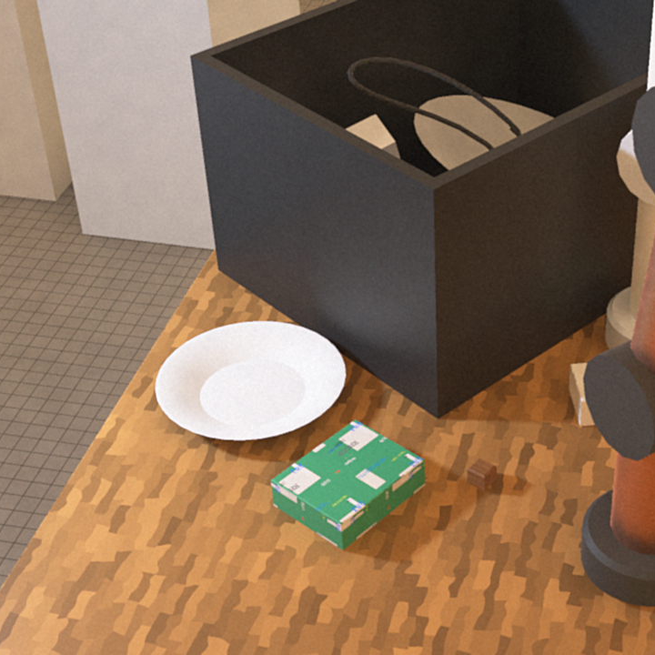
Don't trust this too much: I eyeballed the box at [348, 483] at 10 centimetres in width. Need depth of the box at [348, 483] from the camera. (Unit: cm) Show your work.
Physical span ≈ 9.6 cm
Opposite edges: (298, 521), (396, 444)
Apparent span = sqrt((396 - 298)^2 + (521 - 444)^2) = 125 px
Focal length ≈ 1420 px
Distance = focal length * physical span / apparent span = 1420 * 9.6 / 125 = 109.1 cm
